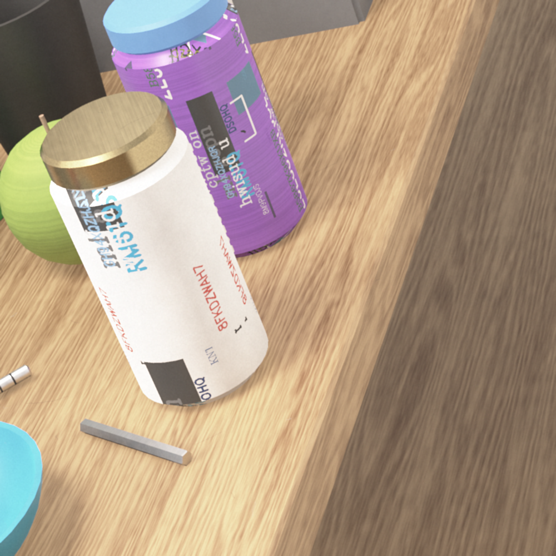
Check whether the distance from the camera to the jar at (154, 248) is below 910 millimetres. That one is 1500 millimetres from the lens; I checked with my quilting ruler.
no
